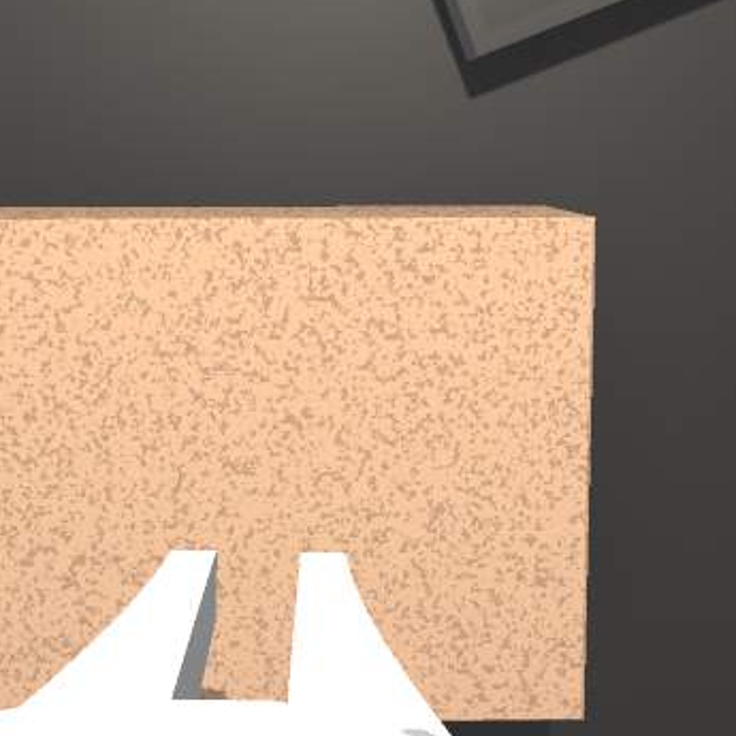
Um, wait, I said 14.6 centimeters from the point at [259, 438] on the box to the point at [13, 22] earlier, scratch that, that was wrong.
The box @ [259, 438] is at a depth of 22.4 centimeters.
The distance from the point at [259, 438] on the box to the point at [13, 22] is 12.1 centimeters.
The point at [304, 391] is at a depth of 22.2 centimeters.
